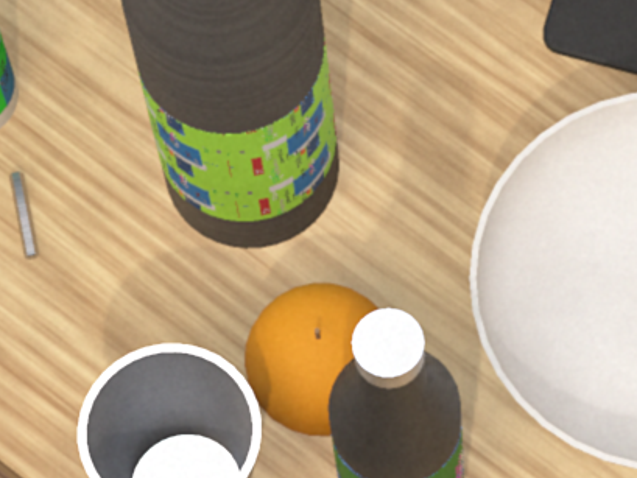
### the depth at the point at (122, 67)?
1.85 m.

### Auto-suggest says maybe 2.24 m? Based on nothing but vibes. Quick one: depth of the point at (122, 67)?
1.85 m.

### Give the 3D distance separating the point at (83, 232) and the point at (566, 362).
0.25 m.

